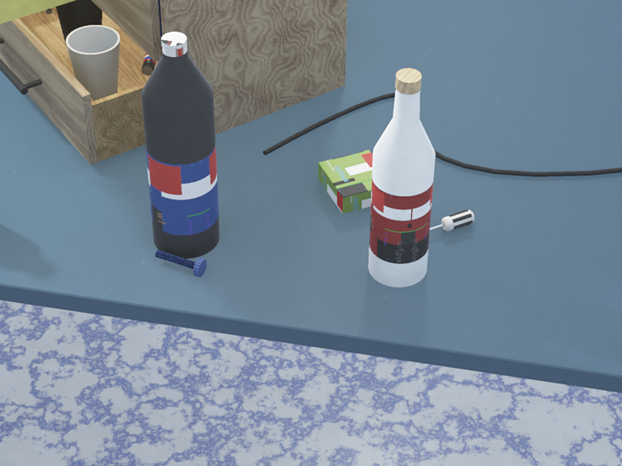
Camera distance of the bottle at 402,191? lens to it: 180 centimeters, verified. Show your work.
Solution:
Distance ≈ 180.0 cm (given)
No estimate is needed, so the answer is 180.0 cm.
